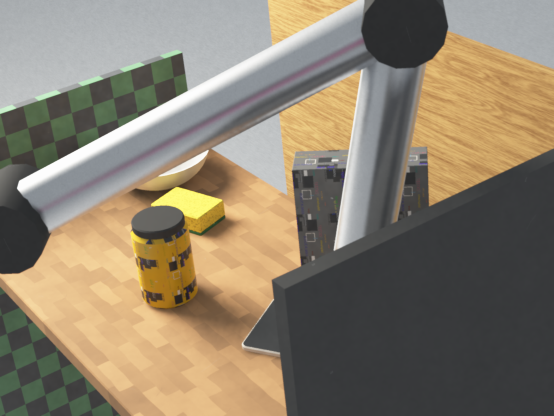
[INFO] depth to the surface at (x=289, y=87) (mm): 1137
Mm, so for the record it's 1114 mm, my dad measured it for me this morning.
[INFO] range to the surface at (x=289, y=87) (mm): 1114
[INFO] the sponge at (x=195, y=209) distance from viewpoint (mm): 1890
